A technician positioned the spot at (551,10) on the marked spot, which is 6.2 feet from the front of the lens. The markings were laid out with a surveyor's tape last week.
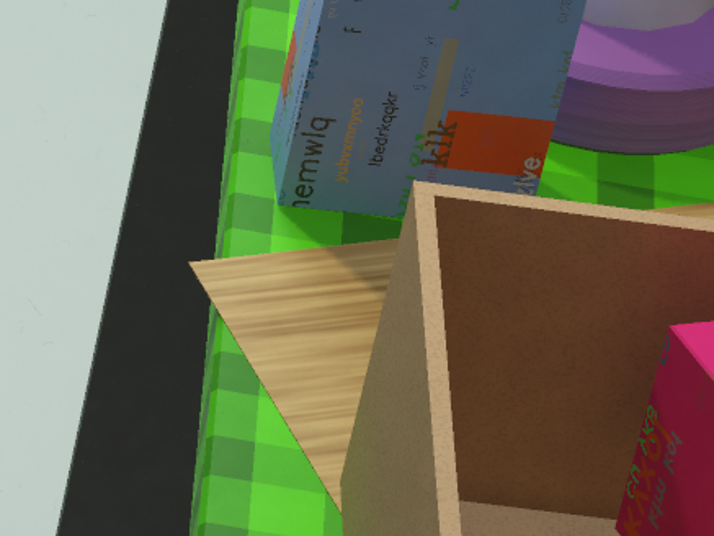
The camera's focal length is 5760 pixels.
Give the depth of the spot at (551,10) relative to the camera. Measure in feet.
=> 6.2 feet.
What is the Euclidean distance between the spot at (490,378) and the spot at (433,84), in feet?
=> About 0.5 feet.
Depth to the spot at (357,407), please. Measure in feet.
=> About 6.1 feet.
